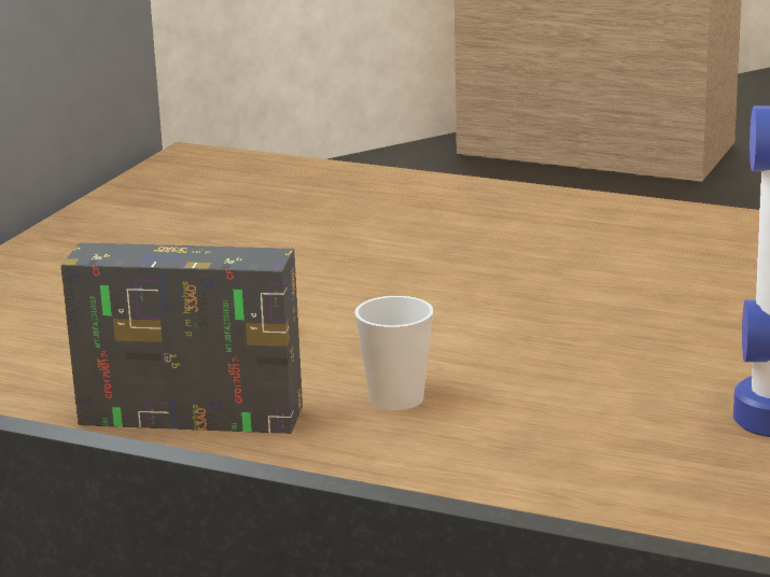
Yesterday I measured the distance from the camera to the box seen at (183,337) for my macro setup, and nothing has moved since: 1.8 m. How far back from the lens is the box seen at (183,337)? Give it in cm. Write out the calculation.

Depth ≈ 180.0 cm (as stated)
Answer: 180.0 cm
